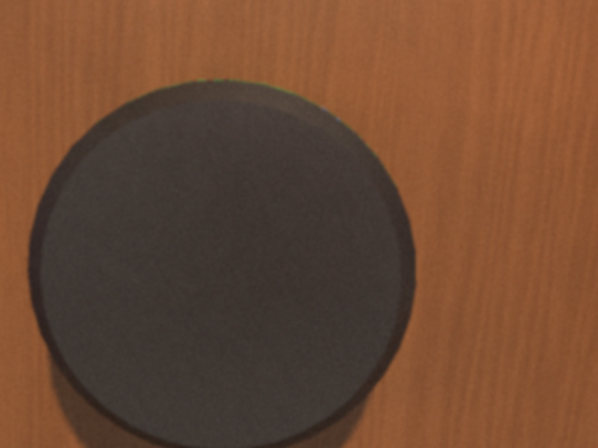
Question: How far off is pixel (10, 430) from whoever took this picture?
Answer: Roughly 20.4 centimeters.

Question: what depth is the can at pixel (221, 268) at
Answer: Close to 16.2 centimeters.

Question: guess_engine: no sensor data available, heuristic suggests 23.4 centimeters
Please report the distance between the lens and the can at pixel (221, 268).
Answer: That's 16.2 centimeters.

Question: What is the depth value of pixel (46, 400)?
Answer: Its depth is about 20.3 centimeters.

